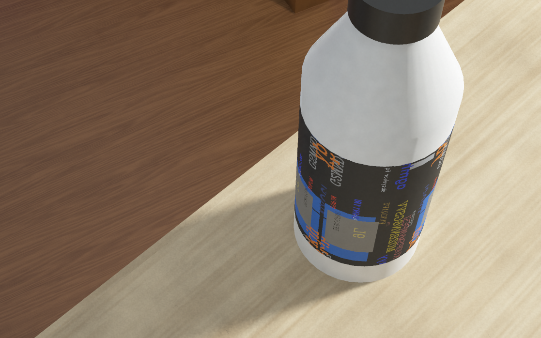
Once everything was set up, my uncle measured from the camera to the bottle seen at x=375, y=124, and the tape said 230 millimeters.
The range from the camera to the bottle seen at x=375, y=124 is 230 millimeters.
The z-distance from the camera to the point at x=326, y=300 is 300 millimeters.
